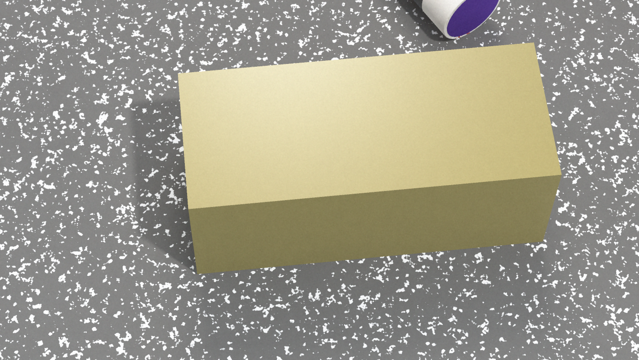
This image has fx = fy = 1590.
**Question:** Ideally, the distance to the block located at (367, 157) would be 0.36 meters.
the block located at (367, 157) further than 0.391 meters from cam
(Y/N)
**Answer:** Y

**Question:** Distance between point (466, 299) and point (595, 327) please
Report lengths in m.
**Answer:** It's about 0.043 meters.

